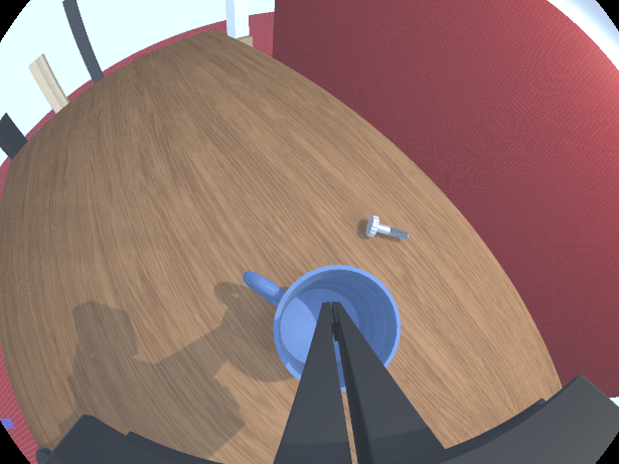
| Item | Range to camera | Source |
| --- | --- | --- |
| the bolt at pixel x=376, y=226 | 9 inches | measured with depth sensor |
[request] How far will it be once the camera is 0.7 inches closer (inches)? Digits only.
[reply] 8.3
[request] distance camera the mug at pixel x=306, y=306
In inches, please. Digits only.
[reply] 8.2
